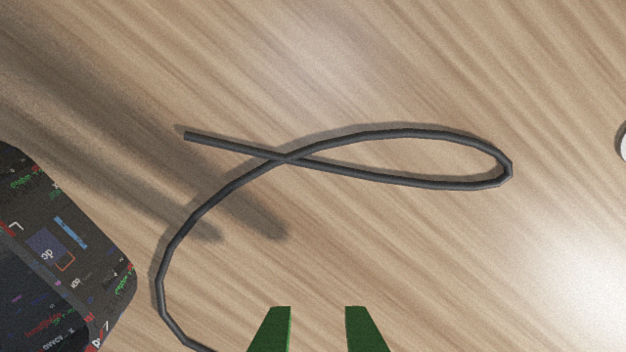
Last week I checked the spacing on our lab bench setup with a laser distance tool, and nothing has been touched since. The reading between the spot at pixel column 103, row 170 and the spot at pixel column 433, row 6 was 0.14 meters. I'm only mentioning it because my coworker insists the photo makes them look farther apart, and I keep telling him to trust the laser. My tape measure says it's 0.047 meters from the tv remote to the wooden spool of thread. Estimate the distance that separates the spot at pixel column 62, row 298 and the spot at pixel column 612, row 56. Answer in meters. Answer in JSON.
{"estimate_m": 0.243}
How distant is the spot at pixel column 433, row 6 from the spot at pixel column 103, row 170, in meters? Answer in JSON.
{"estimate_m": 0.14}
